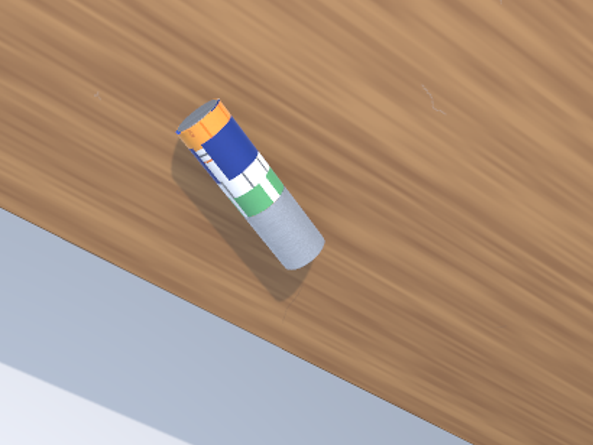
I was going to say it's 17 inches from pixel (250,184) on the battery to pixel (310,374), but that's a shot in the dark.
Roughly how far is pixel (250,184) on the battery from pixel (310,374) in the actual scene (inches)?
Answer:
20.2
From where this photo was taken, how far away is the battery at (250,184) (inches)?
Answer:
8.7
